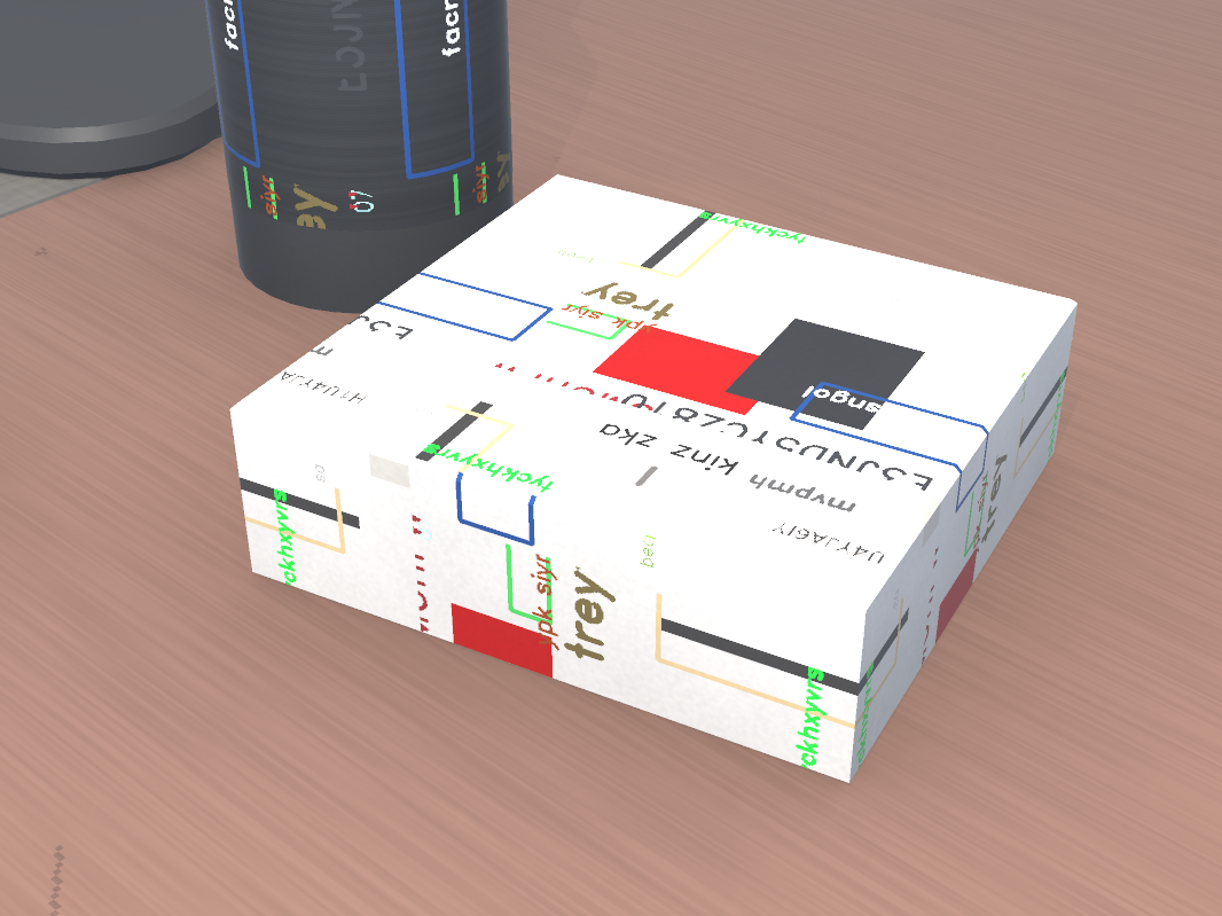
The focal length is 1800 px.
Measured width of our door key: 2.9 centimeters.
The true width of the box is 8.9 centimeters.
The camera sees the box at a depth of 21.2 centimeters.
